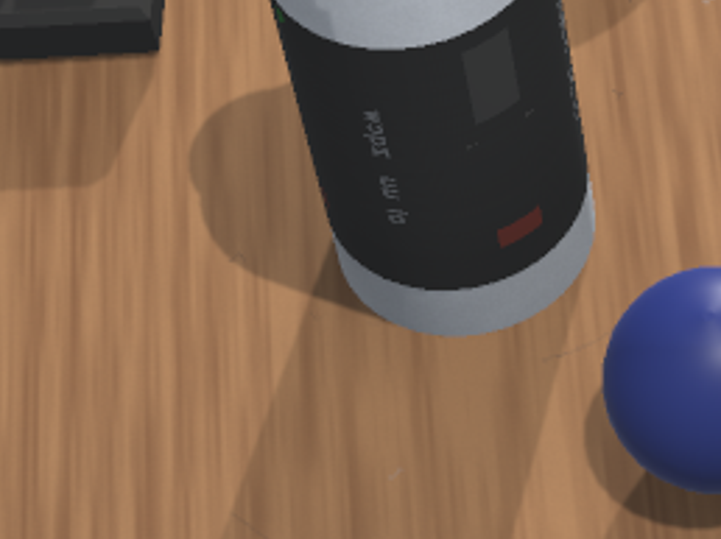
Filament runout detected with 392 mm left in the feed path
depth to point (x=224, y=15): 685 mm.
